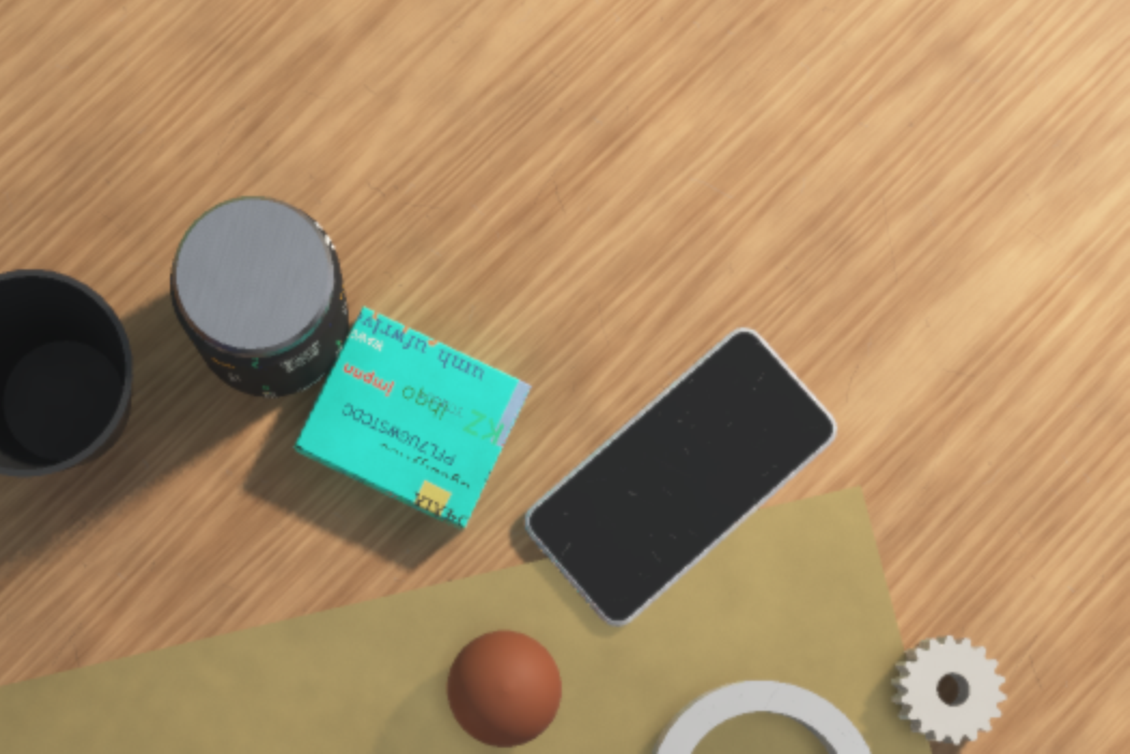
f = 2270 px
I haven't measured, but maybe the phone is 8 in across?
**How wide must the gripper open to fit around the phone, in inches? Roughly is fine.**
Just about 3 in.

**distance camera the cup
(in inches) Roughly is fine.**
I'd estimate 41 in.

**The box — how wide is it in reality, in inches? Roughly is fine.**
roughly 3 in

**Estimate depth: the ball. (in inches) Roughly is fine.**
About 38 in from the camera.

